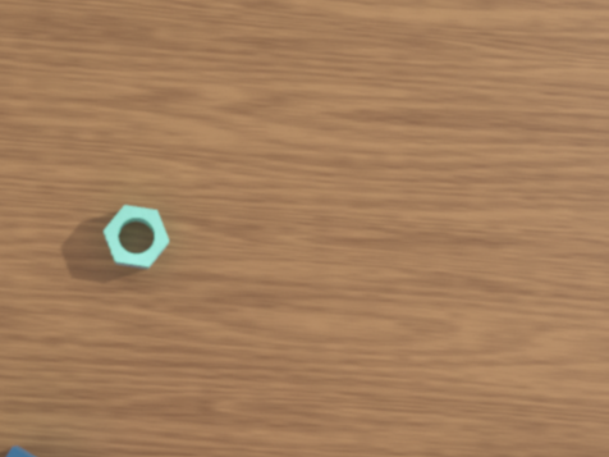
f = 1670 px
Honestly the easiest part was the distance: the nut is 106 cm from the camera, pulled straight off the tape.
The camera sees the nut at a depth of 106 cm.
